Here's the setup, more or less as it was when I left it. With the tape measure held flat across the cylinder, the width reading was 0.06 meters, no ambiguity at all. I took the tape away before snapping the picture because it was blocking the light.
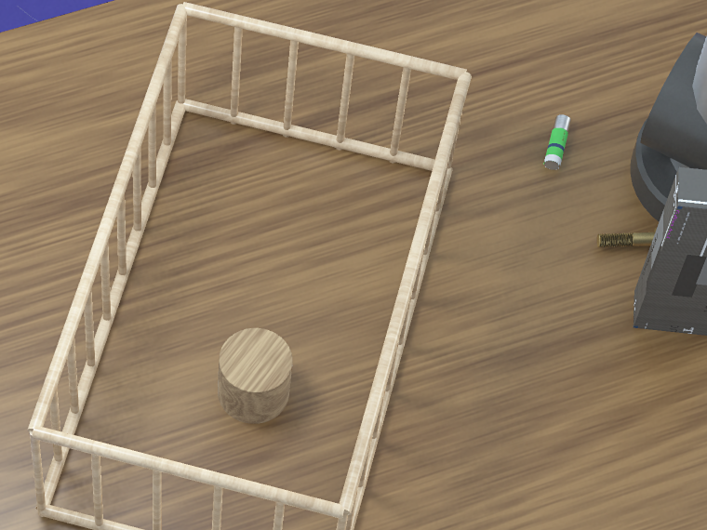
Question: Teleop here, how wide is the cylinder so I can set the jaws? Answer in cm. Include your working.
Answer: True size ≈ 6.0 cm, as given
So the width is 6.0 cm.
